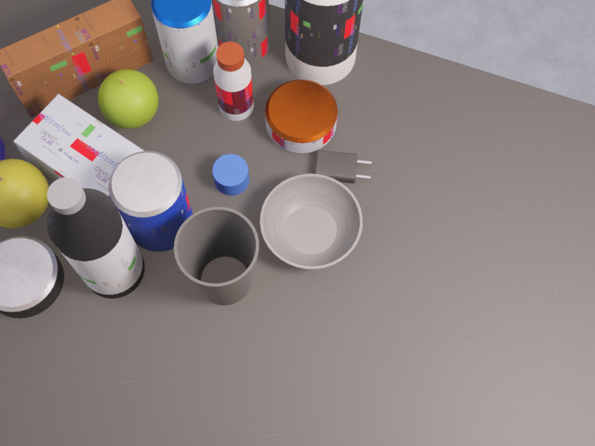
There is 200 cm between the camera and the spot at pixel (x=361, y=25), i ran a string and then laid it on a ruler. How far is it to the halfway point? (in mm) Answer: 1000
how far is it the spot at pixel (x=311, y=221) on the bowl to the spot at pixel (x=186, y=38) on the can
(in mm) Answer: 247
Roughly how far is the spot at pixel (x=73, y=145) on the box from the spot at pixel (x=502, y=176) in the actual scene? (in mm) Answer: 491
